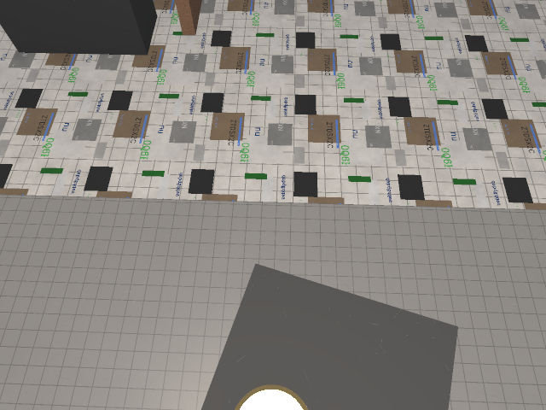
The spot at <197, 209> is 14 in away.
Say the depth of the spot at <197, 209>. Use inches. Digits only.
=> 14
